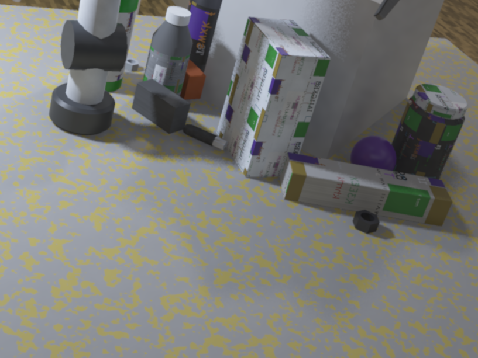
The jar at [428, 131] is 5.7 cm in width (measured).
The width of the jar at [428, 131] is 5.7 cm.
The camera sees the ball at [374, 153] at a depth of 86.6 cm.
